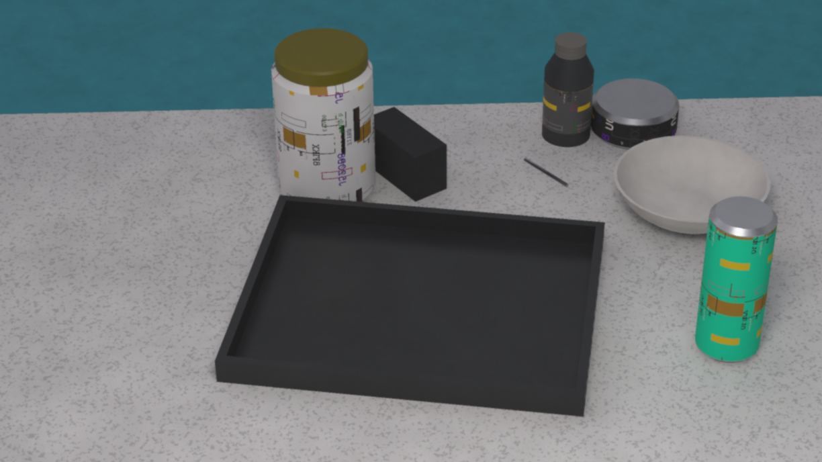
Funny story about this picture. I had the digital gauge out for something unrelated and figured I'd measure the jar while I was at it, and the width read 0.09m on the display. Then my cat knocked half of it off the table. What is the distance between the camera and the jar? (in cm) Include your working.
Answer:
Physical size ≈ 9.0 cm (as stated)
Edge pixels: (274, 116), (373, 113)
Size in the image = sqrt((373 - 274)^2 + (116 - 113)^2) = 99 px
Focal length ≈ 1690 px
Distance = focal length * physical size / size in the image = 1690 * 9.0 / 99 = 153.6 cm
